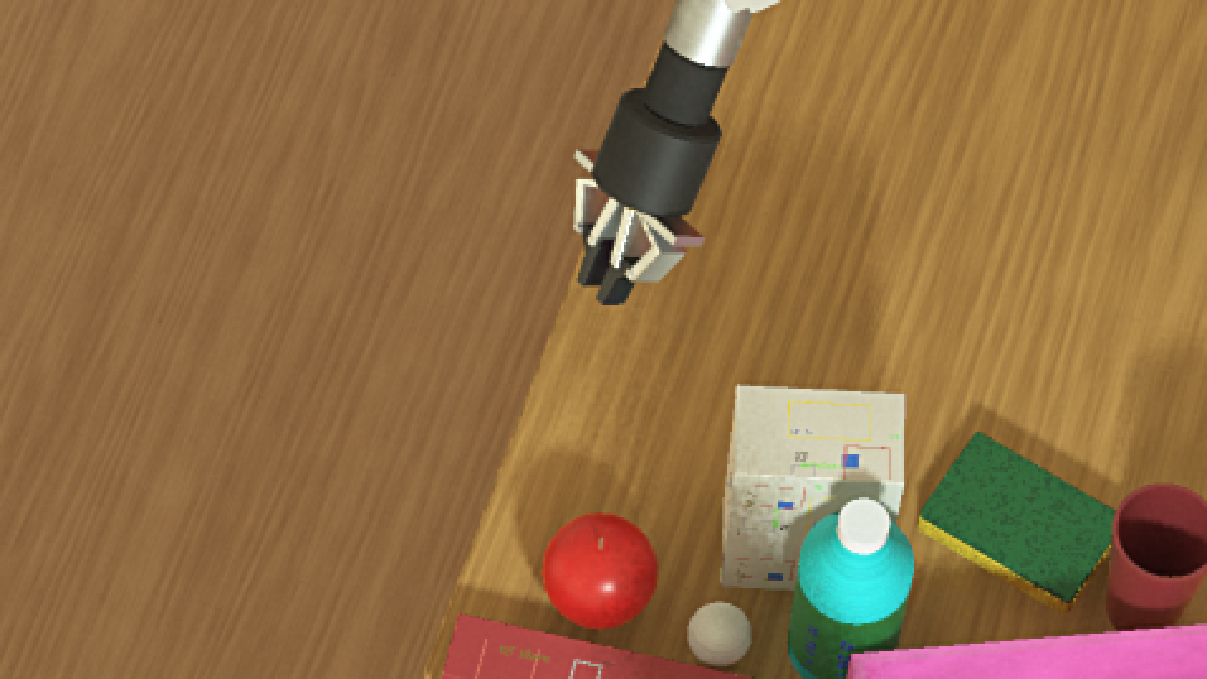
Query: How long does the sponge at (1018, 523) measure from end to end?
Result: 0.11 m
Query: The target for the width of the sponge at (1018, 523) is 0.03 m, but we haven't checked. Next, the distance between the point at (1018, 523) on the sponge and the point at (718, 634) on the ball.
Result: 0.21 m
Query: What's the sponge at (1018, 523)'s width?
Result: 0.08 m
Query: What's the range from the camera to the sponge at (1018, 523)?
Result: 2.58 m
